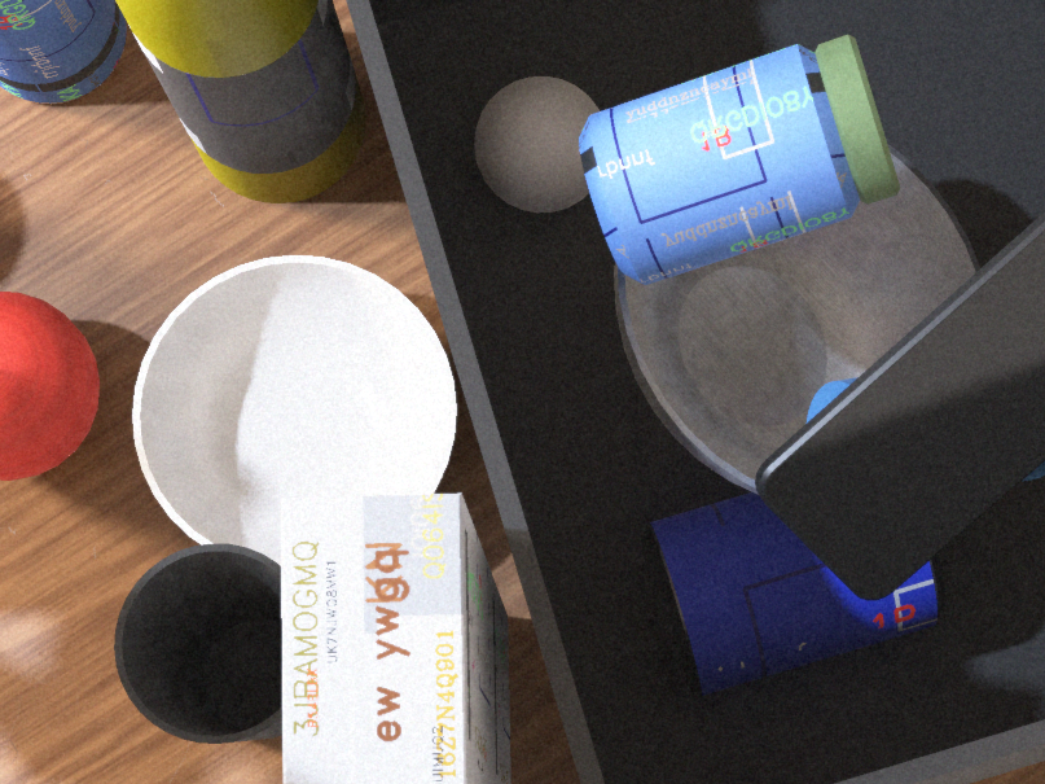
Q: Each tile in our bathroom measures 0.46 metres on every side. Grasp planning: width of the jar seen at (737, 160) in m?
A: about 0.063 metres
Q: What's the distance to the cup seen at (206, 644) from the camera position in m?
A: about 0.993 metres
